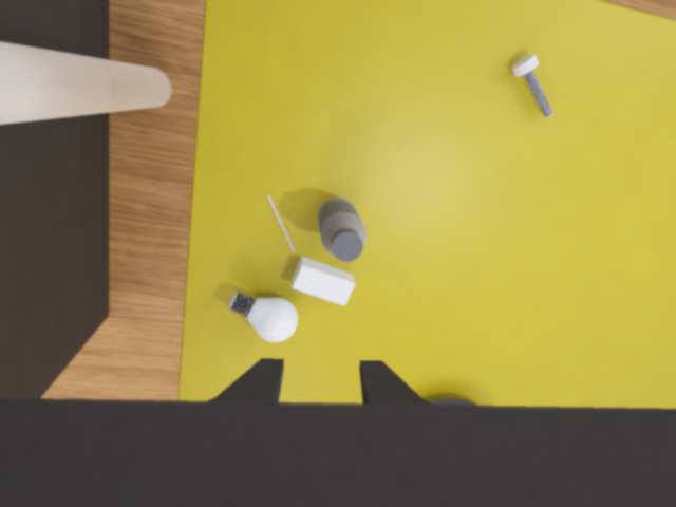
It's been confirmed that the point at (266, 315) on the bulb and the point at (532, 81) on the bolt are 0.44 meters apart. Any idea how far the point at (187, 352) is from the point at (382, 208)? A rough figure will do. 0.35 meters
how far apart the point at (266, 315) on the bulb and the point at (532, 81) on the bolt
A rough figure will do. 0.44 meters
